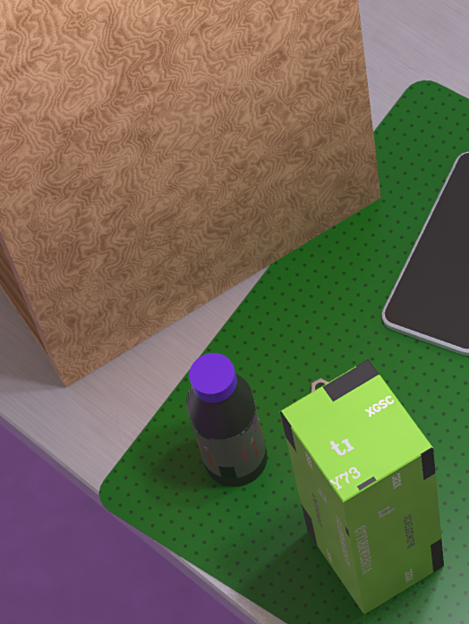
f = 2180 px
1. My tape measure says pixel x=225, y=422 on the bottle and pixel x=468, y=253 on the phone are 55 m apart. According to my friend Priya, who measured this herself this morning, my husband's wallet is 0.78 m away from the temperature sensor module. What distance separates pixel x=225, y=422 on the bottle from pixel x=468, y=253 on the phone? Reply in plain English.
Roughly 0.26 m. The 55 m figure must have the wrong number or unit.
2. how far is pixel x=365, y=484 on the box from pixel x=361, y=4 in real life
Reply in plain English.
Around 0.54 m.
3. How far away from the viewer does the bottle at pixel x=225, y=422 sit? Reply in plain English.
Its depth is about 1.45 m.
